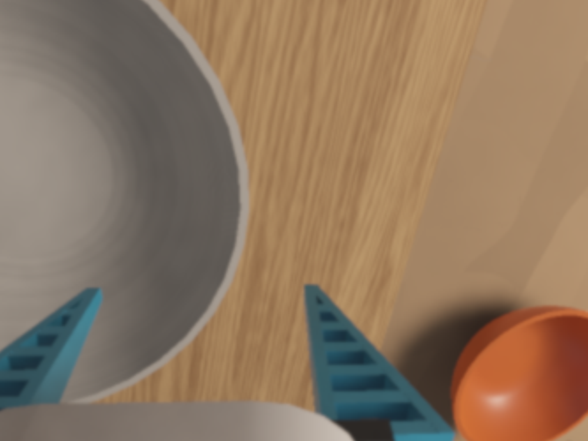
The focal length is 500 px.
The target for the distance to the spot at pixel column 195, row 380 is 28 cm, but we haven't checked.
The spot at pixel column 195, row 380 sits 25.6 cm from the camera.
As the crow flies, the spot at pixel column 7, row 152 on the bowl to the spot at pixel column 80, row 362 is 8.9 cm.
